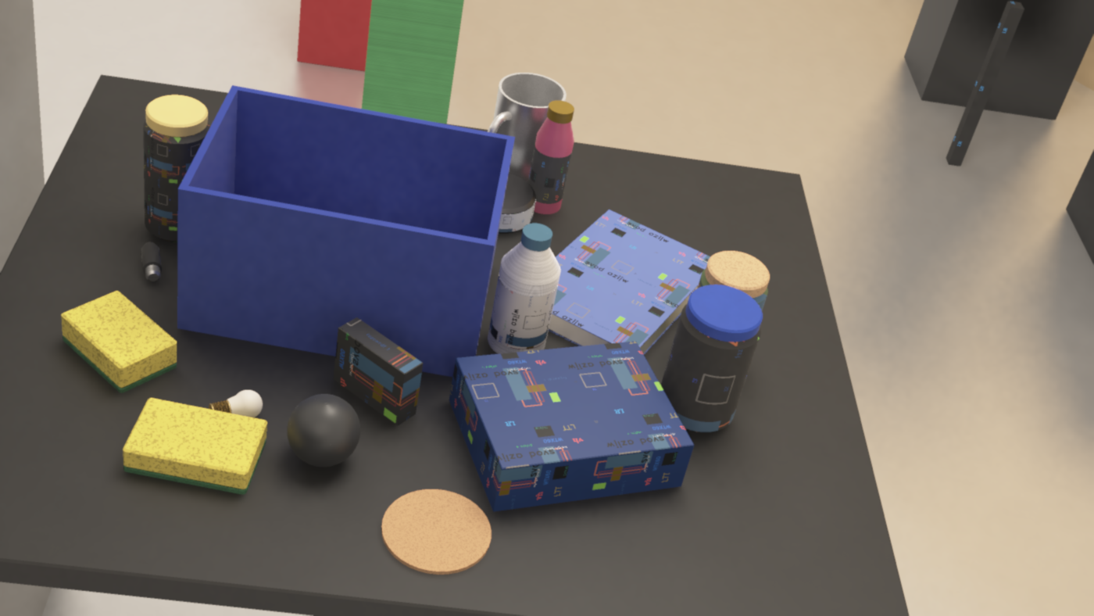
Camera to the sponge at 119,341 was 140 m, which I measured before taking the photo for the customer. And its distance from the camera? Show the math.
140 m can't be right, so I'll go by the picture.
True span: about 7.1 cm
Edge pixels: (94, 367), (143, 313)
Apparent span = sqrt((143 - 94)^2 + (367 - 313)^2) = 73 px
Focal length: about 1430 px
Distance = focal length * true span / apparent span = 1430 * 7.1 / 73 = 139.1 cm
